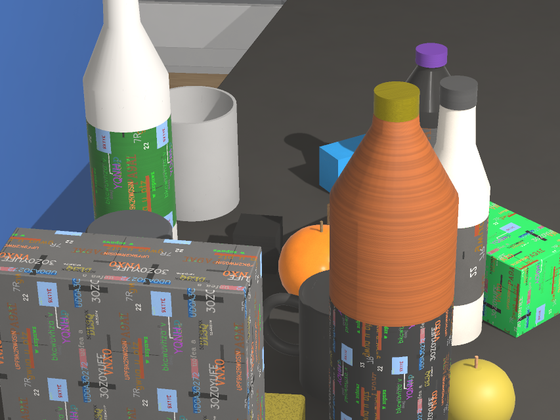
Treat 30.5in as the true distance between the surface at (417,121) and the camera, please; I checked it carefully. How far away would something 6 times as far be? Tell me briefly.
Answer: That comes to 183in.
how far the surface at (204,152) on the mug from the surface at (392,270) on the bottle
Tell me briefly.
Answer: I get 14.9in.
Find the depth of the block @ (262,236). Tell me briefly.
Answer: That's 42.4in.
